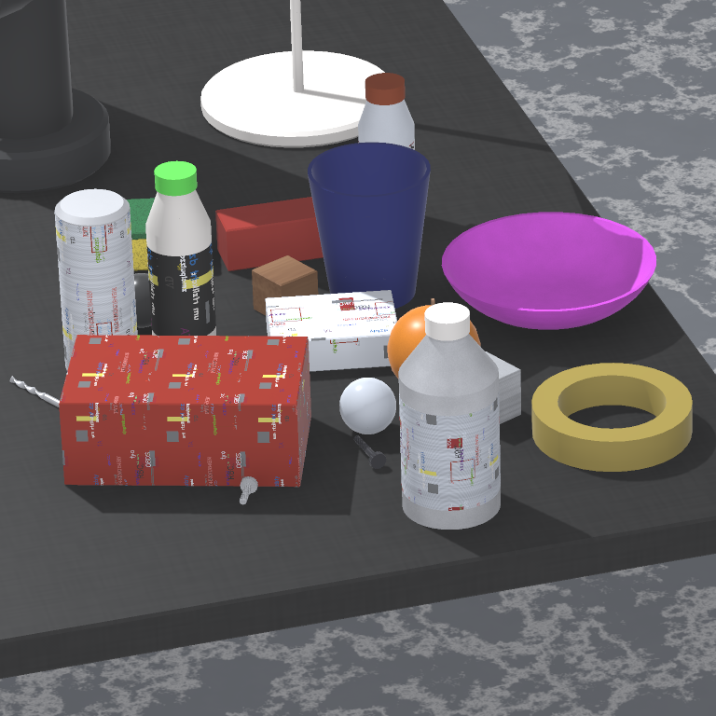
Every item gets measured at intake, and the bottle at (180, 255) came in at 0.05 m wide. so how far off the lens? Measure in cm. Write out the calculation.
Real size = 5.0 cm (as stated)
Endpoints: (147, 250), (212, 247)
Size in pixels = √((212 - 147)² + (250 - 247)²) = 65 px
Focal length ≈ 4470 px
Depth = focal length · real size / size in pixels = 4470 · 5.0 / 65 = 343.8 cm
